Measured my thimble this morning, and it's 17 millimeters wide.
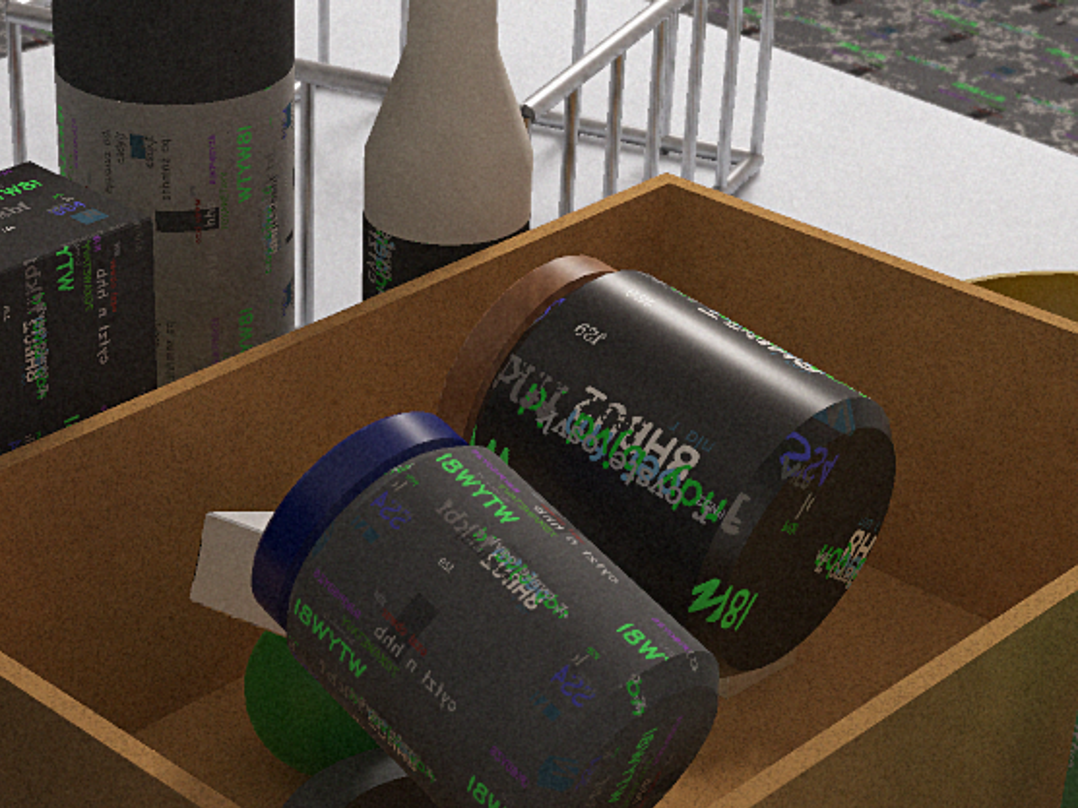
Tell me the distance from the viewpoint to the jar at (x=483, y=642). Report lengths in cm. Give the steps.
Actual span ≈ 7.2 cm
Endpoints: (377, 741), (583, 536)
Span in the image = √((583 - 377)² + (741 - 536)²) = 291 px
Focal length ≈ 2660 px
Depth = focal length × actual span / span in the image = 2660 × 7.2 / 291 = 65.8 cm
